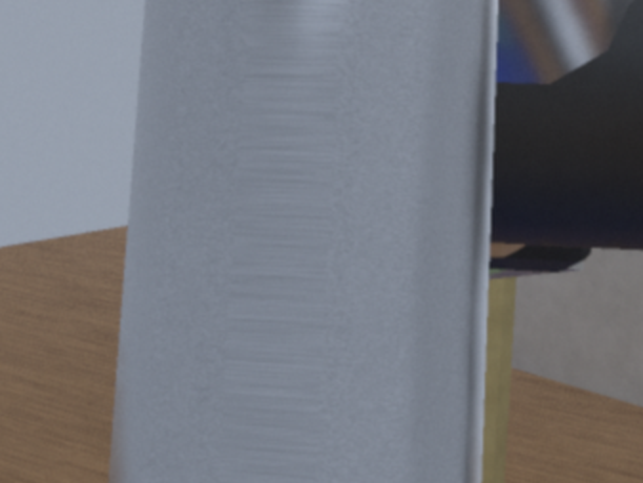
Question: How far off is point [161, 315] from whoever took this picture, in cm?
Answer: ~21.7 cm

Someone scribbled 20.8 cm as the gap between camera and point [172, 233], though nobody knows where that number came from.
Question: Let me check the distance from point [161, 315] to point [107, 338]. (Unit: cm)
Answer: ~429.4 cm

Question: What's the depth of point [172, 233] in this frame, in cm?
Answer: ~21.8 cm

